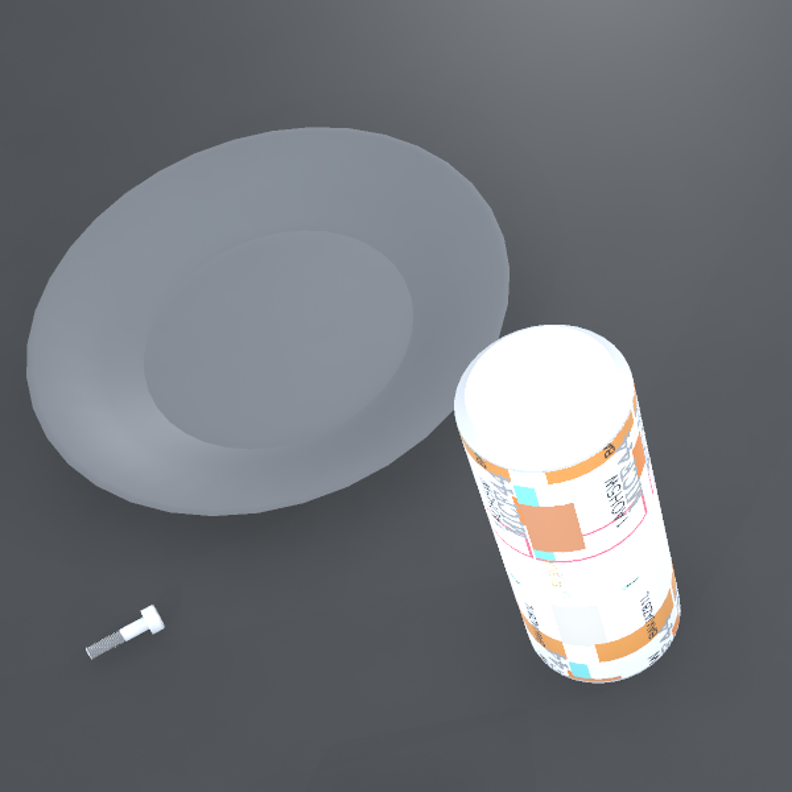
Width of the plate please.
19.1 centimeters.
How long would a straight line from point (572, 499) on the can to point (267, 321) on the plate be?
24.6 centimeters.
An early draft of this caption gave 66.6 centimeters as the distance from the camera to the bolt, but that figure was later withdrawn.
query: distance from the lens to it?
69.3 centimeters.
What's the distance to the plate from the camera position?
77.4 centimeters.
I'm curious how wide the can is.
5.1 centimeters.
